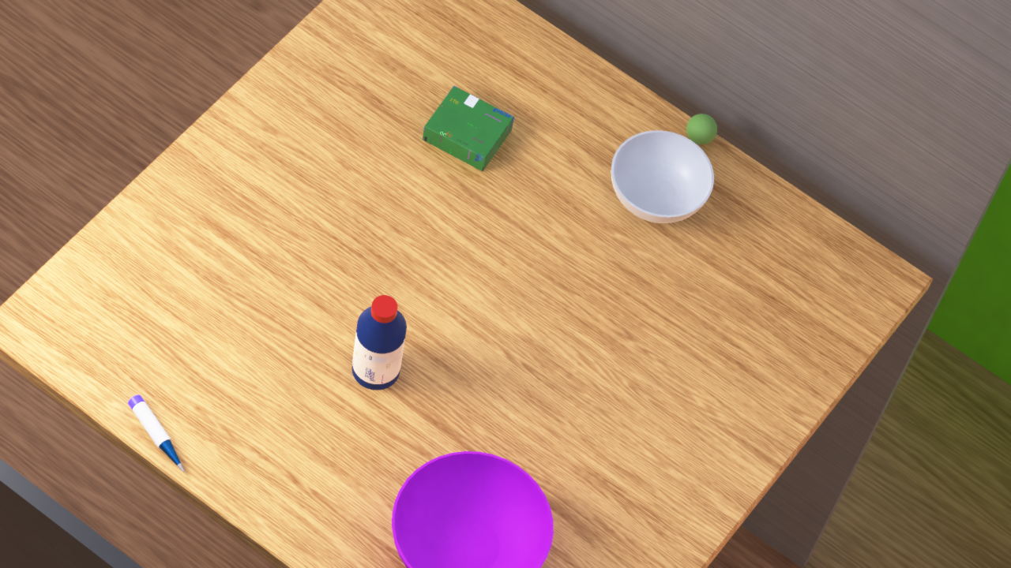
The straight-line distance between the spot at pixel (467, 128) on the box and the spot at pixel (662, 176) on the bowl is 0.26 m.
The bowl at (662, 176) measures 0.13 m across.
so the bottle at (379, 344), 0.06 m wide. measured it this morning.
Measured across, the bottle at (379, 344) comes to 0.06 m.
